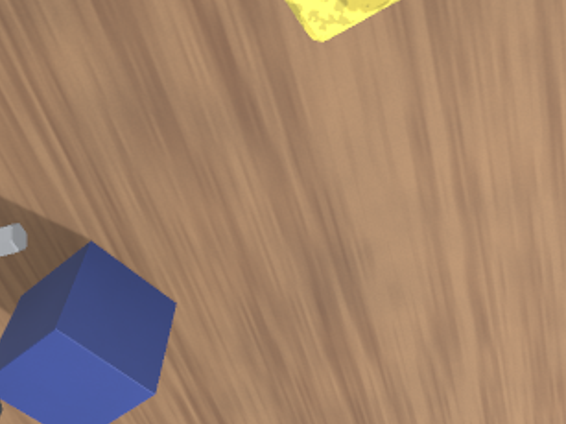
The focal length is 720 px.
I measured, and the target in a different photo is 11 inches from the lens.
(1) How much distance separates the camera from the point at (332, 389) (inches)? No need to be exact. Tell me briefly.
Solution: Around 11 inches.
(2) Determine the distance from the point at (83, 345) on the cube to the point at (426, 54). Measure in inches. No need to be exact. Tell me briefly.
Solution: Just about 5 inches.
